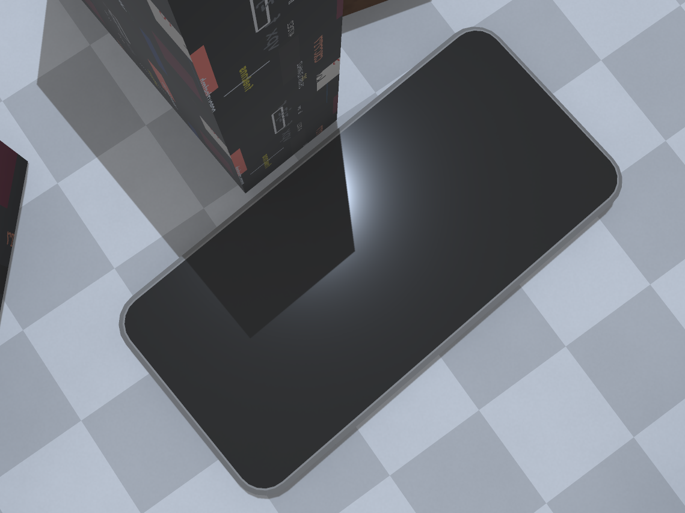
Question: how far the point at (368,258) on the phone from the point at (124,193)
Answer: Around 75mm.

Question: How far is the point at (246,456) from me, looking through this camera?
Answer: Around 213mm.

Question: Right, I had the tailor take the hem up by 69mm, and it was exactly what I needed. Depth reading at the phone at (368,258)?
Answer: Around 223mm.

